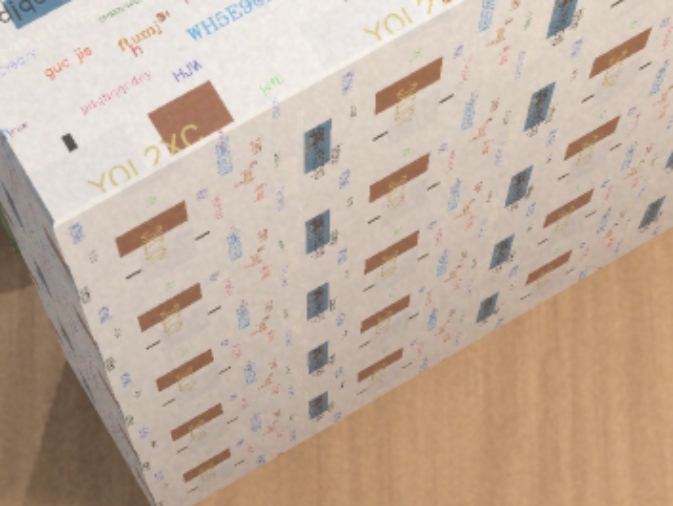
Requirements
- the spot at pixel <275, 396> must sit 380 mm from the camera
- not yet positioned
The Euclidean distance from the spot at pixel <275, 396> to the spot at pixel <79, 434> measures 98 mm.
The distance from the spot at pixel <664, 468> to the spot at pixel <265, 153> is 295 mm.
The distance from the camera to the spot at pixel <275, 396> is 629 mm.
